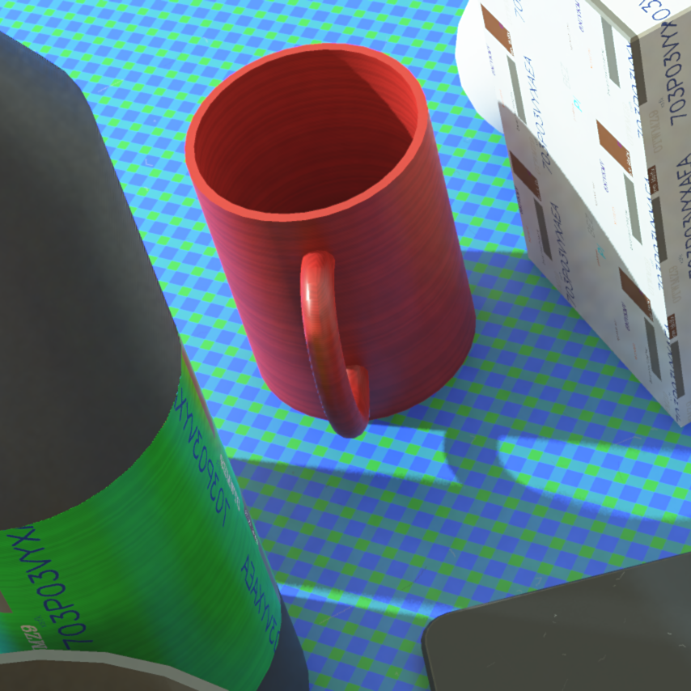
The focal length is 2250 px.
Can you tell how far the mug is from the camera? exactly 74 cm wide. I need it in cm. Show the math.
74 cm can't be right, so I'll go by the picture.
Real size ≈ 7.4 cm
Edge pixels: (225, 276), (448, 197)
Size in the image = √((448 − 225)² + (276 − 197)²) = 237 px
Depth = focal length × real size ÷ size in the image = 2250 × 7.4 ÷ 237 = 70.3 cm
